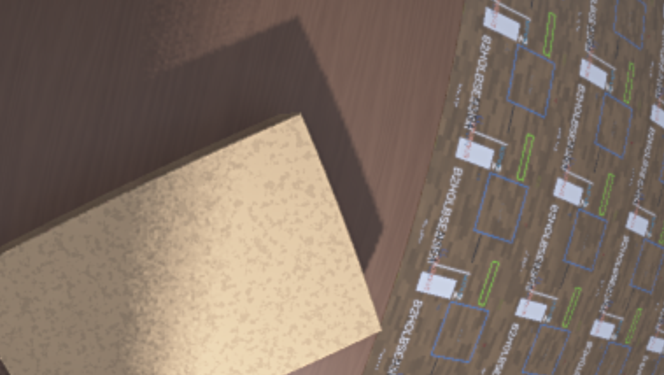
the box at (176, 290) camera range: 11.1in
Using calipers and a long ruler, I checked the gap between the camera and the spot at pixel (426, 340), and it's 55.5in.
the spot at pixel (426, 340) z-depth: 55.5in
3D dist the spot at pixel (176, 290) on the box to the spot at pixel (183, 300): 0.3in
